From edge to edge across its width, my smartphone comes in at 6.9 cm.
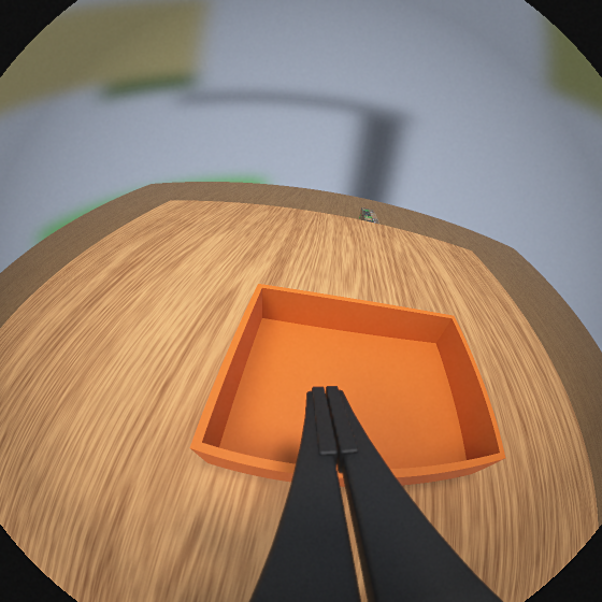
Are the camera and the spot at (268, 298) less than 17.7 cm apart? no
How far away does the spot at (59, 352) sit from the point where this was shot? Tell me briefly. 15.3 cm from the camera.
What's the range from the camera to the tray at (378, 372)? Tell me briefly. Estimated at 19.3 cm.
